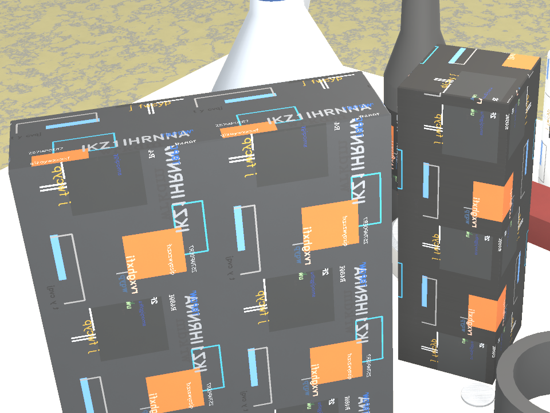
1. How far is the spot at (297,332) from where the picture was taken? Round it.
58 cm.
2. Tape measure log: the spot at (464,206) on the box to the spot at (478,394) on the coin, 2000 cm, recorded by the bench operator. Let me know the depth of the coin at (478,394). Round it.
73 cm.
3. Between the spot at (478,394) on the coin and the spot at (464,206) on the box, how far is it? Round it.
That 2000 cm doesn't fit this picture. I'd estimate 14 cm.
